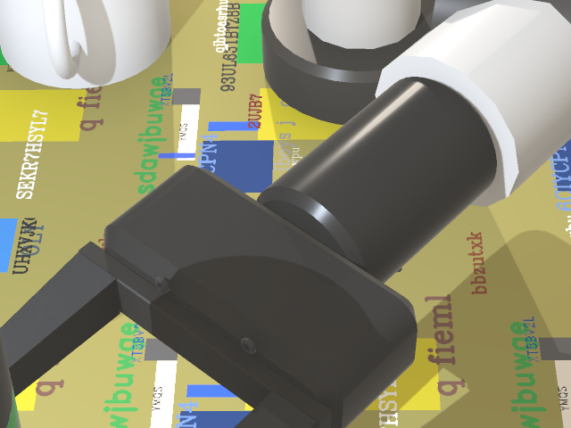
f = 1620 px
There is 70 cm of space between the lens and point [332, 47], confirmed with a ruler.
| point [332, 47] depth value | 70 cm. |
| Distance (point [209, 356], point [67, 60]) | 29.8 cm. |
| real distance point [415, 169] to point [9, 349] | 11.8 cm. |
